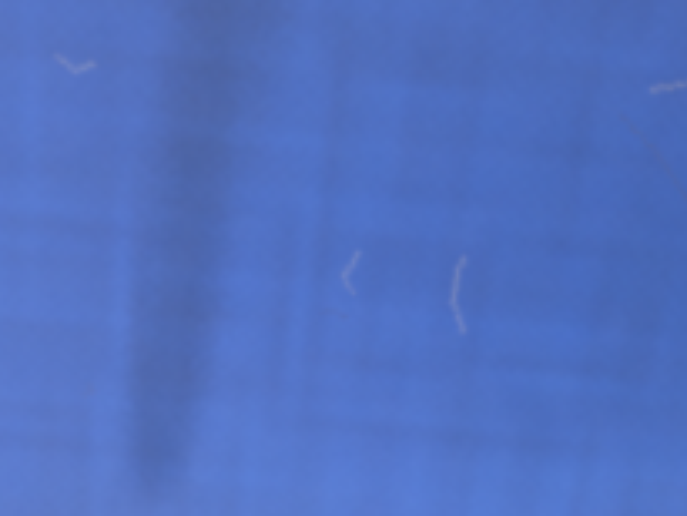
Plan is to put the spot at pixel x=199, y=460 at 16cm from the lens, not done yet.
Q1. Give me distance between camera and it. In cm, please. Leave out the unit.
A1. 12.4

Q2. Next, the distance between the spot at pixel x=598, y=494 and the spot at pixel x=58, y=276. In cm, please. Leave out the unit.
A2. 7.4

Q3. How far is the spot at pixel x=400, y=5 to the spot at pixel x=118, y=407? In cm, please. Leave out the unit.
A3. 5.9

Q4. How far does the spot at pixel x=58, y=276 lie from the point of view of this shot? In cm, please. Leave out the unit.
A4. 11.9

